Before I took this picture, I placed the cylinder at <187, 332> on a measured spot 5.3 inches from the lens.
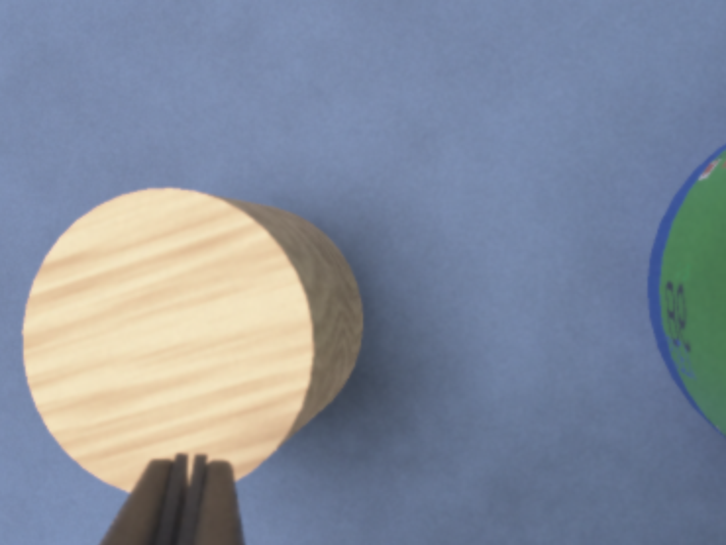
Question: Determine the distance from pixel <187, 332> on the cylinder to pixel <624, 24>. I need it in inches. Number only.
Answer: 3.9

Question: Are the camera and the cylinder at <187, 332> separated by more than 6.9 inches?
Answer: no

